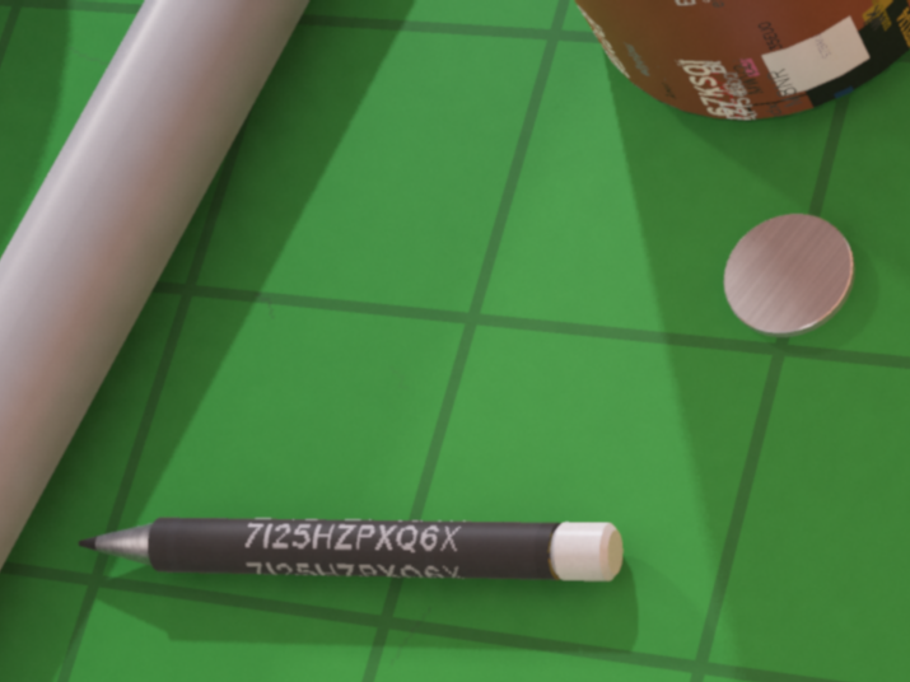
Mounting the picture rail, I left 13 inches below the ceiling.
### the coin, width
0.8 inches

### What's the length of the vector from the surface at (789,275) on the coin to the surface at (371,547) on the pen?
3.1 inches

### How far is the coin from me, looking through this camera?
20 inches

